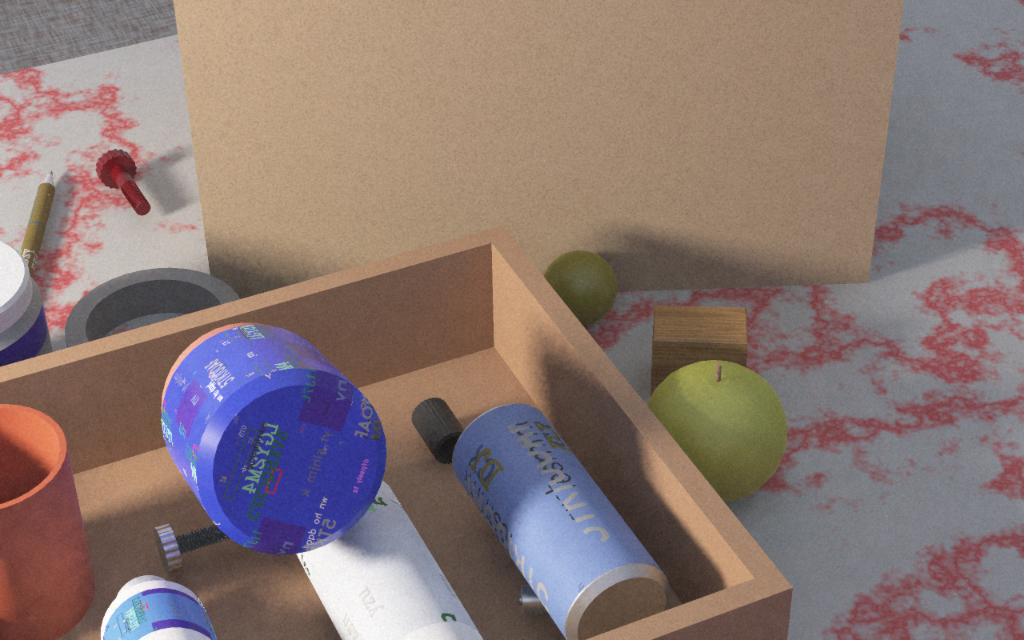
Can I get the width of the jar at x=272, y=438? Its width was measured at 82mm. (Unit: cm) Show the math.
Actual size = 8.2 cm (as stated)
So the width is 8.2 cm.
